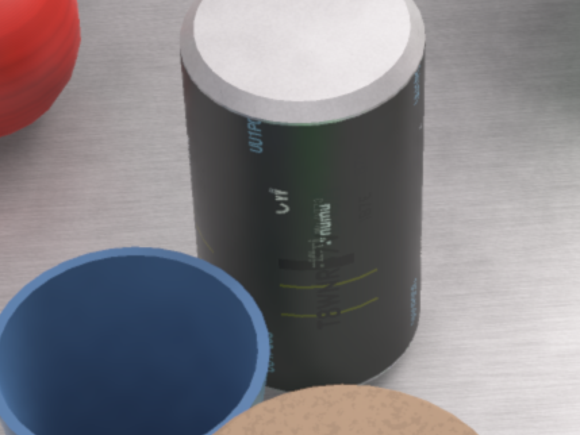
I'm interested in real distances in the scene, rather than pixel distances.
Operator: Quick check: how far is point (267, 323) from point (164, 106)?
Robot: 13.4 centimeters
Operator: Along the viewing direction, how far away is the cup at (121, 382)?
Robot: 65.5 centimeters
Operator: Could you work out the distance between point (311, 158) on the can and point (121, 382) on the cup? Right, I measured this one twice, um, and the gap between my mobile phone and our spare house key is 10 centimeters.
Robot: 8.7 centimeters
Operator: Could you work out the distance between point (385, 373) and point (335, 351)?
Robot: 2.9 centimeters
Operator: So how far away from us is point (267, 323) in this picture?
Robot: 67.5 centimeters
